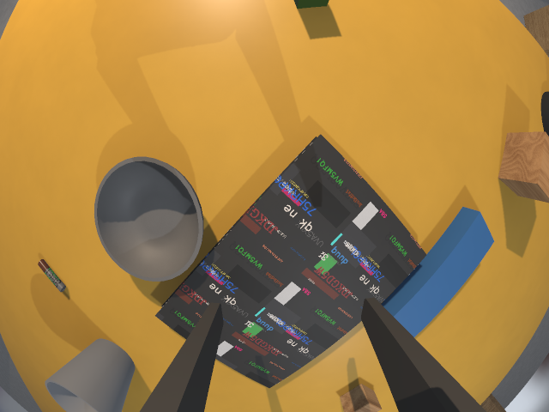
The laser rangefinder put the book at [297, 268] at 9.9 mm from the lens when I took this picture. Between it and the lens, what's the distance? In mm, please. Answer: 9.9 mm can't be right. It looks like about 174 mm.
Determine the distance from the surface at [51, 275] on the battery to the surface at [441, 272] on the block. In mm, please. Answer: 395 mm
